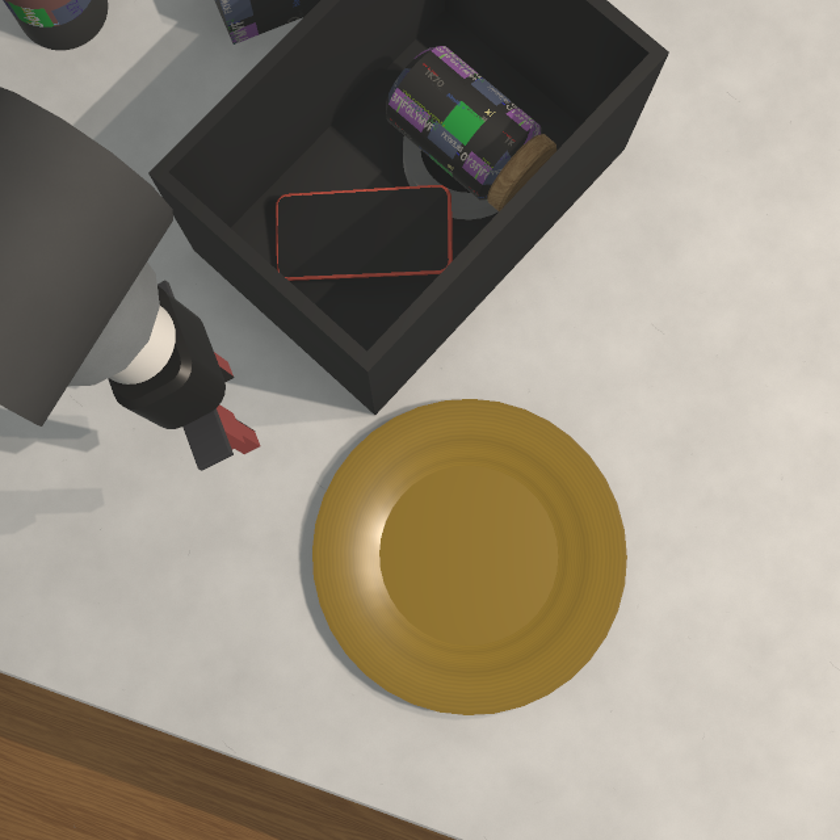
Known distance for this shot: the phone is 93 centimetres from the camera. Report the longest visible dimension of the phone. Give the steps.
Depth ≈ 93.0 cm (from the question)
Edges: (276, 236), (450, 229)
Span in the image = √((450 - 276)² + (236 - 229)²) = 174 px
Focal length ≈ 1190 px
Physical span = depth × span in the image / focal length = 93.0 × 174 / 1190 = 13.6 cm
